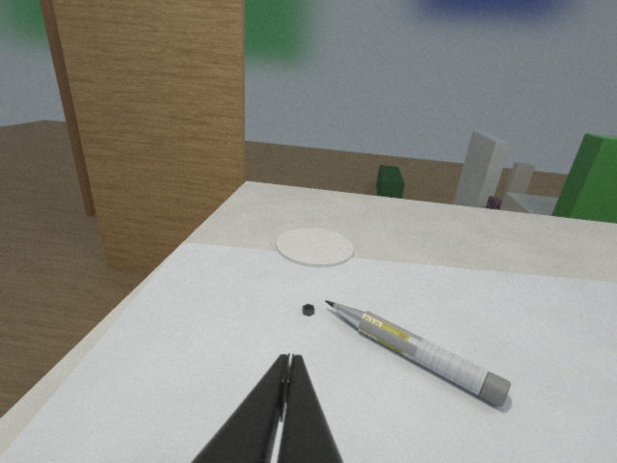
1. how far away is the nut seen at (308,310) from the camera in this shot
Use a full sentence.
The distance from the camera to the nut seen at (308,310) is 280 millimetres.
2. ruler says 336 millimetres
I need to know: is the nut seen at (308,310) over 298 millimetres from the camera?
Yes
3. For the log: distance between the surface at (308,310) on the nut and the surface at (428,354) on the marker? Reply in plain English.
Straight-line distance, the surface at (308,310) on the nut to the surface at (428,354) on the marker: 115 millimetres.
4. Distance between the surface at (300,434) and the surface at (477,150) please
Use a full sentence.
A string stretched from the surface at (300,434) to the surface at (477,150) would measure 2937 millimetres.
